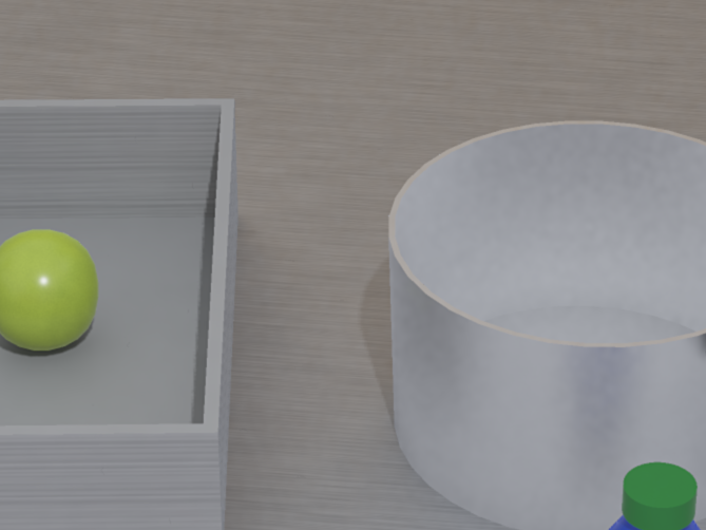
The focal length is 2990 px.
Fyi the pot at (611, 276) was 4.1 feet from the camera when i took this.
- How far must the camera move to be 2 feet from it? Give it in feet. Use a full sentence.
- That would be 2.1 feet.
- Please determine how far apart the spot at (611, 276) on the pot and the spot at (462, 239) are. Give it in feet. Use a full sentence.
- The spot at (611, 276) on the pot and the spot at (462, 239) are 0.2 feet apart.
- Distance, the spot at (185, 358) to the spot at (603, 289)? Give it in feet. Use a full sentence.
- The spot at (185, 358) and the spot at (603, 289) are 0.6 feet apart.
